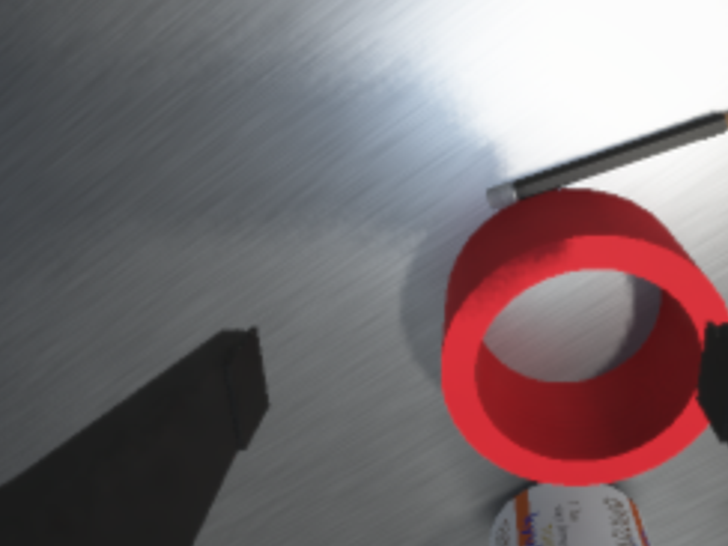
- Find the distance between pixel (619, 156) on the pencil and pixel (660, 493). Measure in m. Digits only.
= 0.169
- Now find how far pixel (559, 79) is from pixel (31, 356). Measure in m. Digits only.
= 0.238
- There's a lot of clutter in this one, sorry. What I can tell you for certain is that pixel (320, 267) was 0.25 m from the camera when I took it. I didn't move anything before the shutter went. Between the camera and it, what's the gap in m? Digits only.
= 0.25
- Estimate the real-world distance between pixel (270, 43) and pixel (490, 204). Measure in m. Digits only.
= 0.093
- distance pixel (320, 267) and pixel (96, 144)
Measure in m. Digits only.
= 0.088
